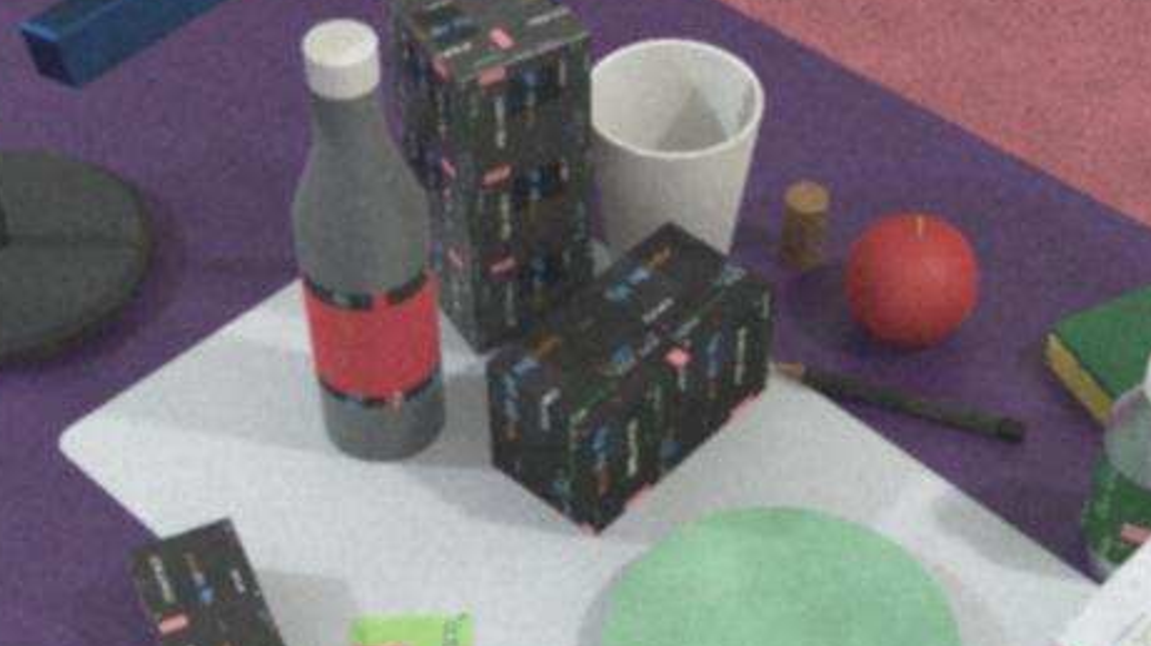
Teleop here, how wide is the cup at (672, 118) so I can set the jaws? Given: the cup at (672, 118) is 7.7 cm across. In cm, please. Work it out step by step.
Physical size = 7.7 cm (from the question)
No estimate is needed, so the answer is 7.7 cm.
